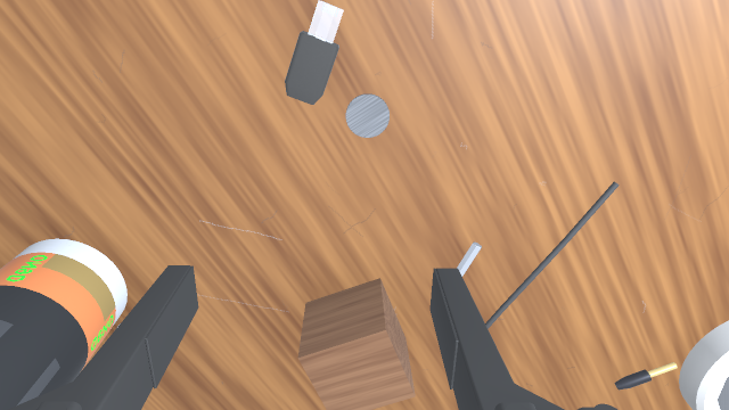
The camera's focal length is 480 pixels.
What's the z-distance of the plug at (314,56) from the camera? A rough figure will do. 21 cm
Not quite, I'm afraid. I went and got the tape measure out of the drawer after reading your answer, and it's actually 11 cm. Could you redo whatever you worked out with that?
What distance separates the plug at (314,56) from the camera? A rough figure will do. 11 cm
